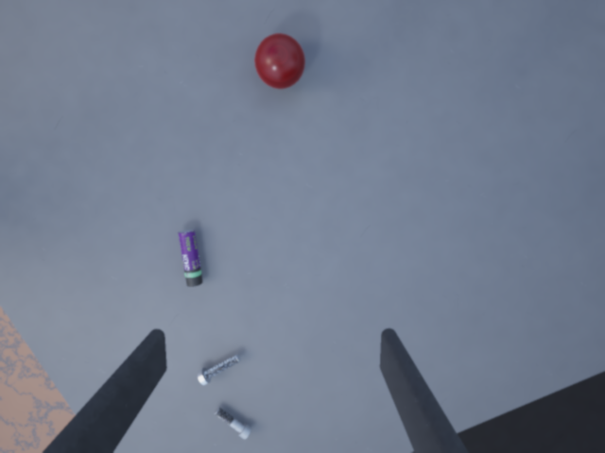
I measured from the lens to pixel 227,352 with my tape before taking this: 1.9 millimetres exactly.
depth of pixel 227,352 It looks closer to 341 millimetres, so I'd double-check that 1.9 millimetres.
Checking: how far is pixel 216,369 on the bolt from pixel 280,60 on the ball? 276 millimetres.
